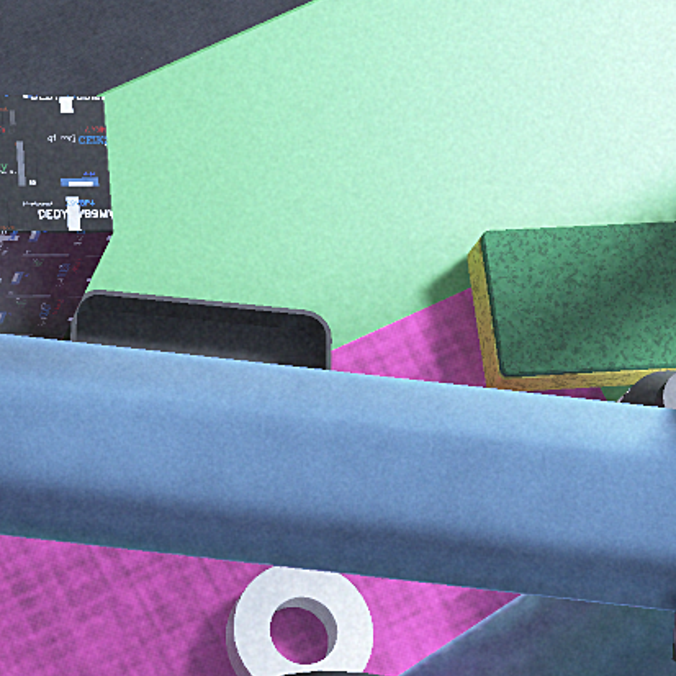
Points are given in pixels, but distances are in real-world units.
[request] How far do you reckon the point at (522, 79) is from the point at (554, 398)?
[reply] Taking depth into account, the point at (522, 79) and the point at (554, 398) are 68.6 cm apart.
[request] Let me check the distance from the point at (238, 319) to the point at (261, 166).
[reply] A string stretched from the point at (238, 319) to the point at (261, 166) would measure 8.4 cm.
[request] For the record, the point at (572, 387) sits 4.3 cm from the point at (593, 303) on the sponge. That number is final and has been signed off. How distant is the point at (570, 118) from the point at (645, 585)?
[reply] The segment joining the point at (645, 585) and the point at (570, 118) has a length of 70.6 cm.
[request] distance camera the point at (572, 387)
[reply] In camera coordinates, the point at (572, 387) has a depth of 168.5 cm.
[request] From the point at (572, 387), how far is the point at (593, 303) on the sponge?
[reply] A string stretched from the point at (593, 303) on the sponge to the point at (572, 387) would measure 4.3 cm.
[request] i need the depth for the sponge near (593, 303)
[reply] Relative to the camera, the sponge near (593, 303) sits at a depth of 167.2 cm.
